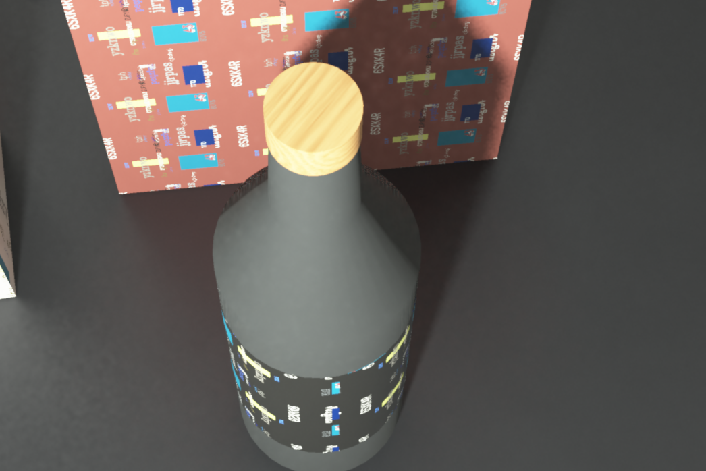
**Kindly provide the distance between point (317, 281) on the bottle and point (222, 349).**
Around 22.7cm

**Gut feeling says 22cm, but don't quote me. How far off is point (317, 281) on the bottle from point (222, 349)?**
Around 22.7cm

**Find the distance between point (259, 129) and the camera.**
Around 76.2cm

